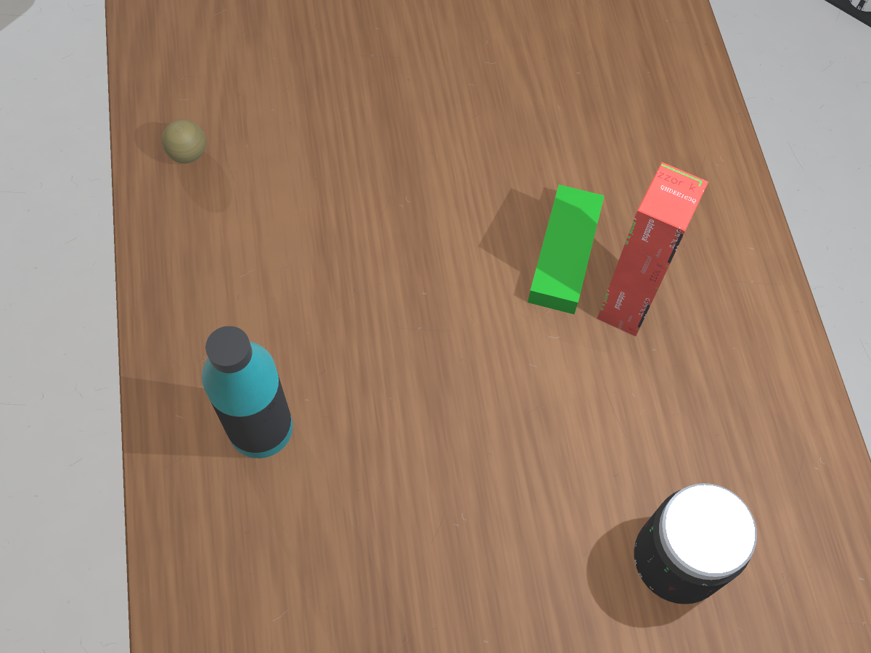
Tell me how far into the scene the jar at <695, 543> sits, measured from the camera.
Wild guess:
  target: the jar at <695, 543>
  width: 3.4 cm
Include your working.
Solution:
Real size ≈ 7.0 cm
Opposite edges: (658, 507), (731, 580)
Size in the image = √((731 − 658)² + (580 − 507)²) = 103 px
Focal length ≈ 1040 px
Depth = focal length × real size ÷ size in the image = 1040 × 7.0 ÷ 103 = 70.7 cm
